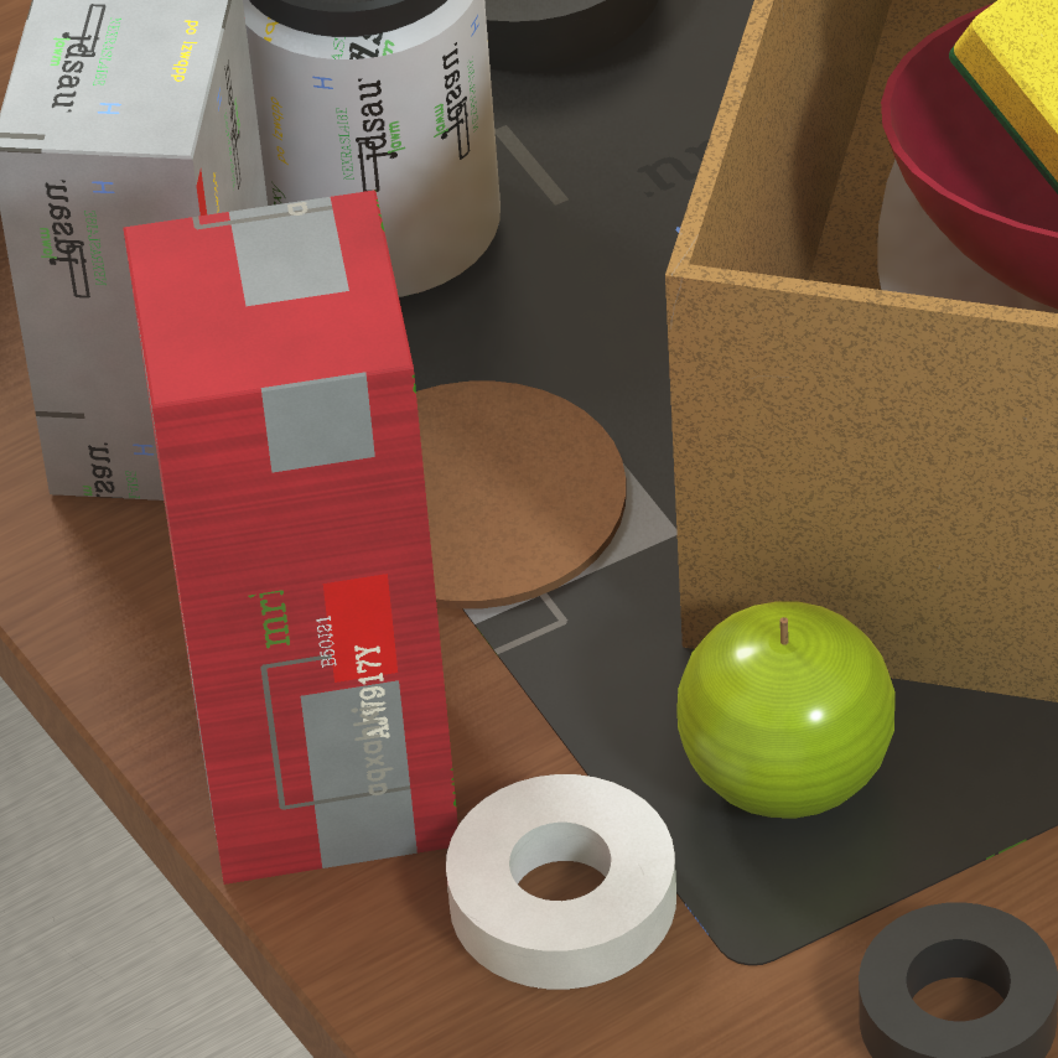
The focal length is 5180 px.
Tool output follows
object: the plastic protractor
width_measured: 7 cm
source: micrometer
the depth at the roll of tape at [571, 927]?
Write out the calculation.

Real size ≈ 7.1 cm
Opposite edges: (447, 881), (675, 881)
Apparent size = 675 - 447 = 228 px
Distance = focal length · real size / apparent size = 5180 · 7.1 / 228 = 161.3 cm
